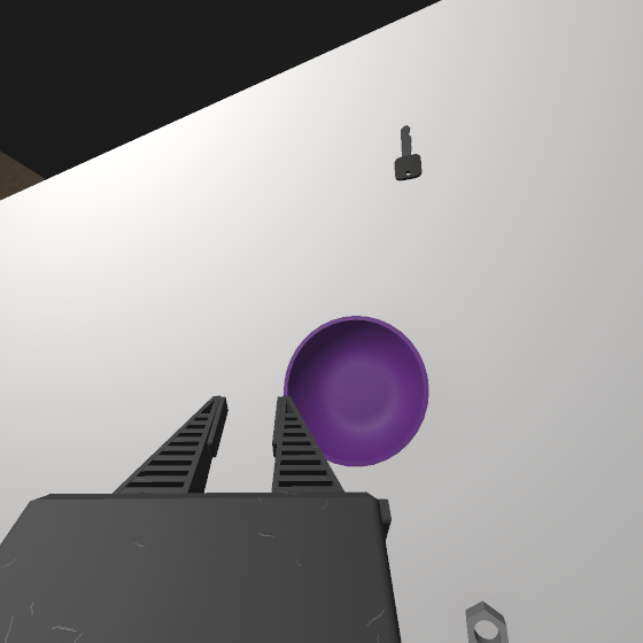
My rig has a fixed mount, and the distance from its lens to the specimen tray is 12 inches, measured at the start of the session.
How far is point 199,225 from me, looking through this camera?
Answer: ~13.4 inches
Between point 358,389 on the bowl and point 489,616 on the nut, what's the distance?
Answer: ~5.4 inches
